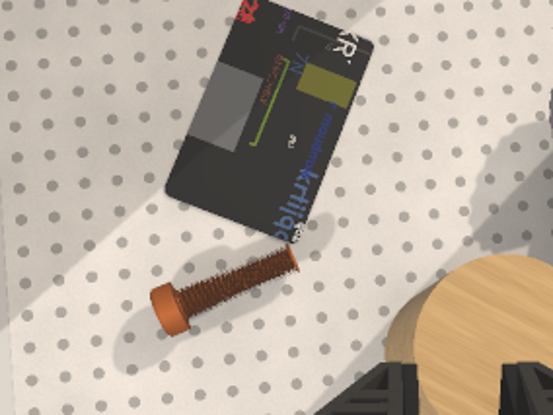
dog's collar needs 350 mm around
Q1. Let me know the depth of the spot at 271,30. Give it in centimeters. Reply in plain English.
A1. The depth is 31.9 centimetres.

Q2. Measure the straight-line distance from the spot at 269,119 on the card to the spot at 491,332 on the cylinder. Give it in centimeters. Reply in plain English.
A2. It comes to 13.3 centimetres.

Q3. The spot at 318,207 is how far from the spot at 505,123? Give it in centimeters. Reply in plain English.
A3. approx 8.1 centimetres

